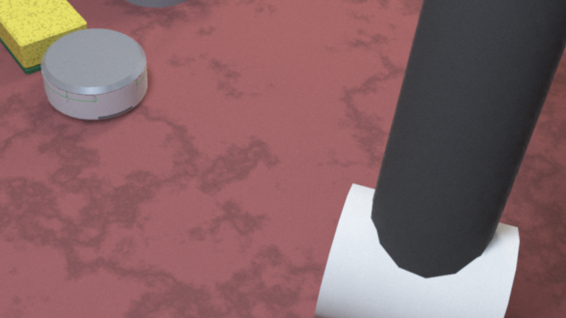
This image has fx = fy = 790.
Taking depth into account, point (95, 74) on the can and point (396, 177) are 372 millimetres apart.
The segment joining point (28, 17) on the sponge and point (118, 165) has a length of 171 millimetres.
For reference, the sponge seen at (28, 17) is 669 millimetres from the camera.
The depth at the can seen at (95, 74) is 620 millimetres.
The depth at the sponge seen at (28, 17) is 669 millimetres.
